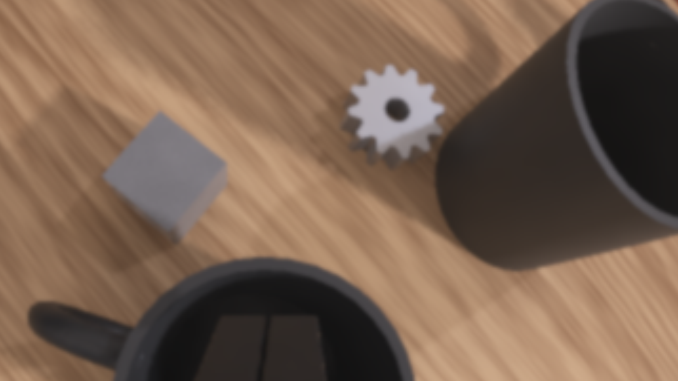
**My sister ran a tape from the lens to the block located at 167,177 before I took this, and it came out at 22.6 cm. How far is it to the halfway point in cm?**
That would be 11.3 cm.

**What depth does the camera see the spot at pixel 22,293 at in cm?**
It's 23.6 cm away.

